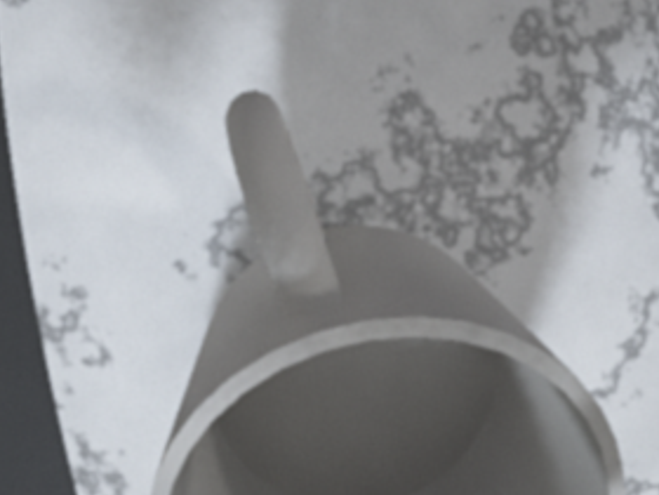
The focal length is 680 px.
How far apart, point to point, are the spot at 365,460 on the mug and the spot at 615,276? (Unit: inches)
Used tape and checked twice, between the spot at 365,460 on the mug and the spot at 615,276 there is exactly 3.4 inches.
3.4 inches.
